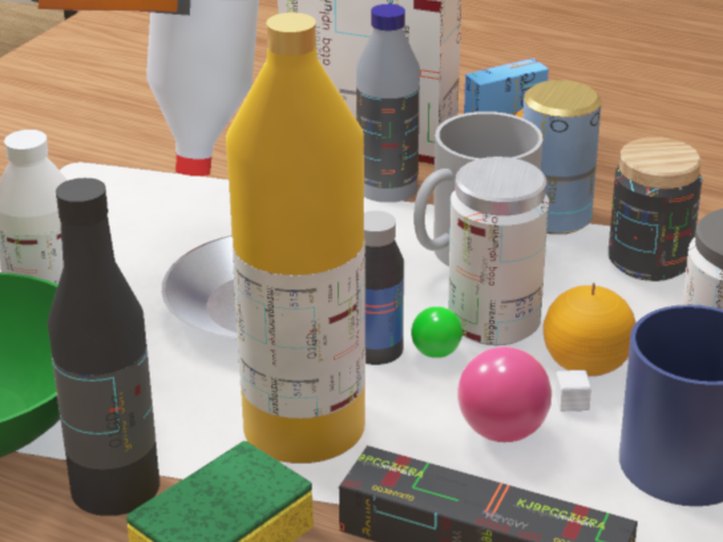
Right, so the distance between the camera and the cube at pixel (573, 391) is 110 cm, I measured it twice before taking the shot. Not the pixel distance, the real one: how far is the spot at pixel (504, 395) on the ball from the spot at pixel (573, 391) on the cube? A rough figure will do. 8 cm
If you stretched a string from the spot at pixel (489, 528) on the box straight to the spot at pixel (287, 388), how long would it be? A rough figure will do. 18 cm
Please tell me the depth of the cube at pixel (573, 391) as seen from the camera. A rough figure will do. 110 cm
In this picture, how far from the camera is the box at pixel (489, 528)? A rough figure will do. 95 cm
